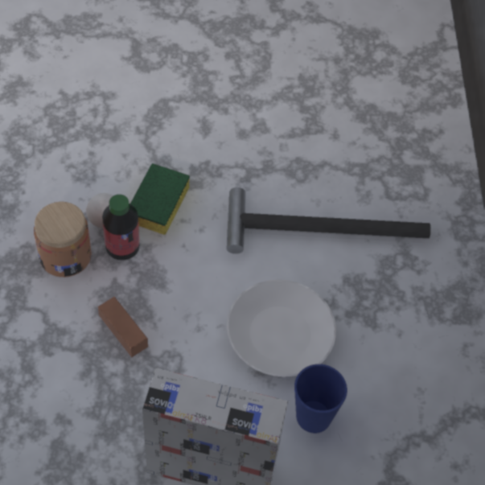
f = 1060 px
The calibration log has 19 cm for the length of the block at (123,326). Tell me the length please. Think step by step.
Actual size = 19.0 cm, as given
No estimate is needed, so the answer is 19.0 cm.
